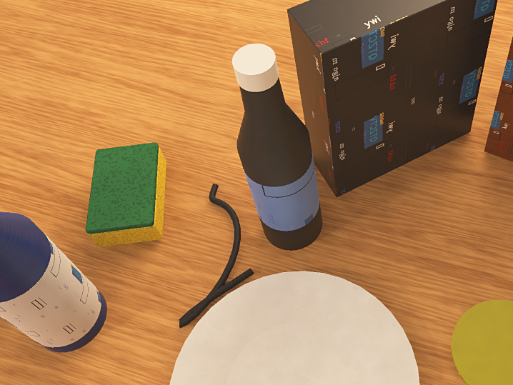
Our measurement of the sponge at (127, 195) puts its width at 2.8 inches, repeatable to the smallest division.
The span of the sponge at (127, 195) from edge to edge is 2.8 inches.
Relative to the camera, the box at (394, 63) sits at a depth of 20.1 inches.
